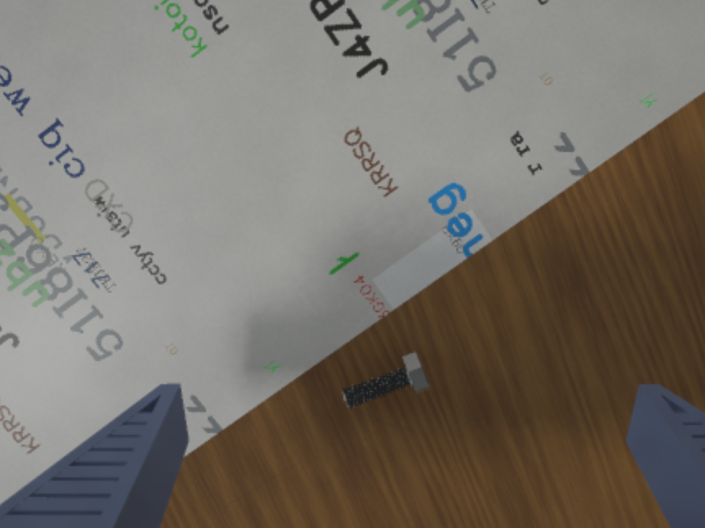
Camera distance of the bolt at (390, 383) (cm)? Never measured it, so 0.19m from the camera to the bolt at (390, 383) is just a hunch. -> 16.3
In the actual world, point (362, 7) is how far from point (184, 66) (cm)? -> 4.5
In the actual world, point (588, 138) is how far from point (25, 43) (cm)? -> 13.9
